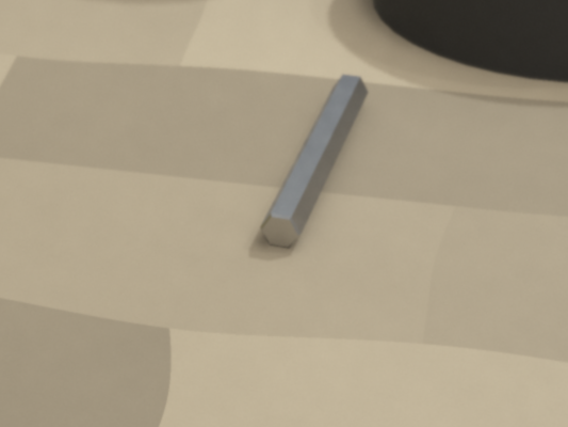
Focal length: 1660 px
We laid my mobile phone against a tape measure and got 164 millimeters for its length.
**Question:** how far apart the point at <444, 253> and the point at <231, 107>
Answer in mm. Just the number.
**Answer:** 78

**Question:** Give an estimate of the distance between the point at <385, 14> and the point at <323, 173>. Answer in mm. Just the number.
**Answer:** 98

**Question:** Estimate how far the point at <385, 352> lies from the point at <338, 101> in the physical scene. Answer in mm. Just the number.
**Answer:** 91

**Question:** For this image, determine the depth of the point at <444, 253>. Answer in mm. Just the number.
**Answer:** 337

